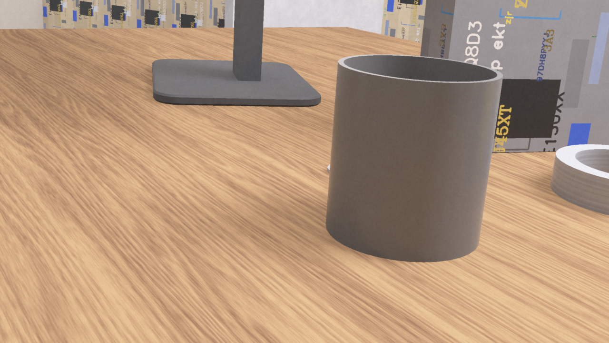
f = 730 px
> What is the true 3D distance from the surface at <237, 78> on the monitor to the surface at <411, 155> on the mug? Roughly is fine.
46 cm
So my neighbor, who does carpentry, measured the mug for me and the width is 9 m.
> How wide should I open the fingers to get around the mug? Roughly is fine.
I think there's been a mix-up: it looks like 9 cm, not 9 m.
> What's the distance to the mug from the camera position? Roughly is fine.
37 cm
